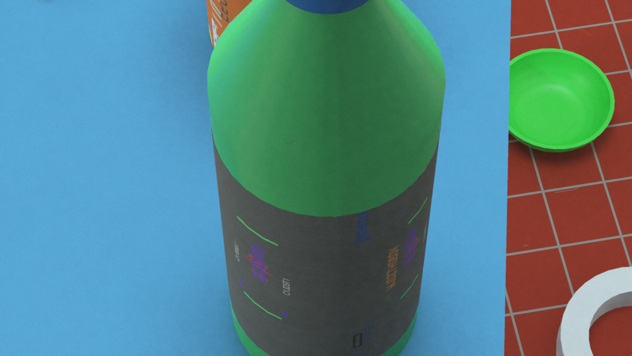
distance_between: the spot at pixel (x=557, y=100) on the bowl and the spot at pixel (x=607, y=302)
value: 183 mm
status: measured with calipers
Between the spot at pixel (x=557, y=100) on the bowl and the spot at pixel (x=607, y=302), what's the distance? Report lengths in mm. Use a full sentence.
As the crow flies, the spot at pixel (x=557, y=100) on the bowl to the spot at pixel (x=607, y=302) is 183 mm.
